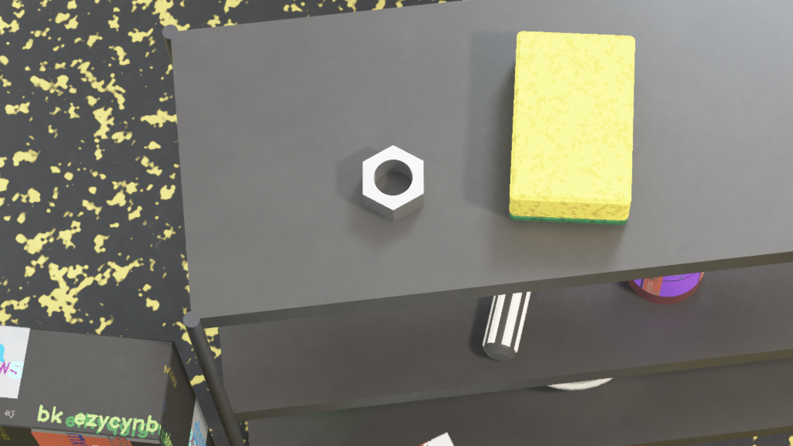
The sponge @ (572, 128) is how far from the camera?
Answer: Its depth is about 1.22 m.
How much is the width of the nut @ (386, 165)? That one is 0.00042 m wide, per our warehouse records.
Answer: Roughly 0.03 m. The 0.00042 m figure must have the wrong number or unit.
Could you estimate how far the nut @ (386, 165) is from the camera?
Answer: About 1.23 m from the camera.
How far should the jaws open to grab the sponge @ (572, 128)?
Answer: roughly 0.06 m
